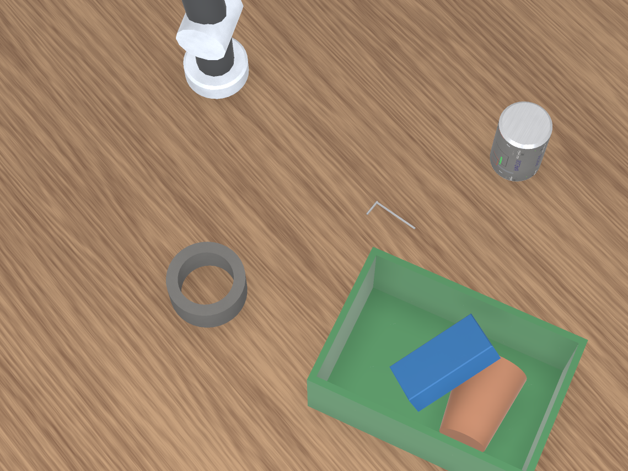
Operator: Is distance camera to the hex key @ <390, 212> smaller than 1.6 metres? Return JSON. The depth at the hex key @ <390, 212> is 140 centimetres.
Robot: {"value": true}
